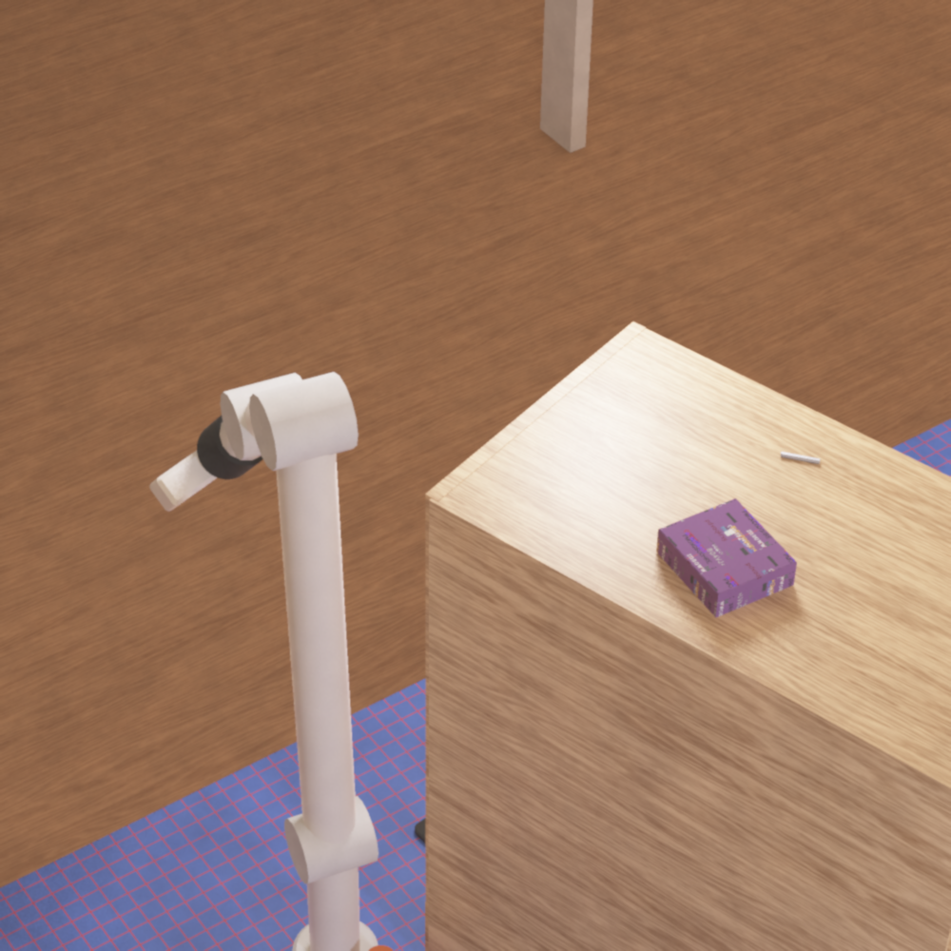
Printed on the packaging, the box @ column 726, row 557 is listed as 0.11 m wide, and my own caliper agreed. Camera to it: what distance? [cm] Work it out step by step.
Actual span = 11.0 cm, as given
Edge pixels: (690, 517), (763, 597)
Apparent span = √((763 - 690)² + (597 - 517)²) = 108 px
Focal length ≈ 2480 px
Distance = focal length × actual span / apparent span = 2480 × 11.0 / 108 = 252.6 cm
